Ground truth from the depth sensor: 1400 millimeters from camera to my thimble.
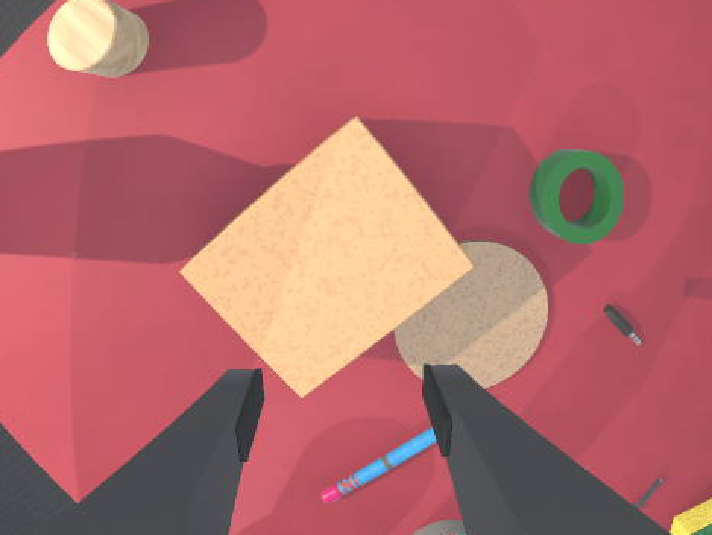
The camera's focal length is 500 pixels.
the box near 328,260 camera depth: 204 millimeters
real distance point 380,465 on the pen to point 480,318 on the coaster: 108 millimeters
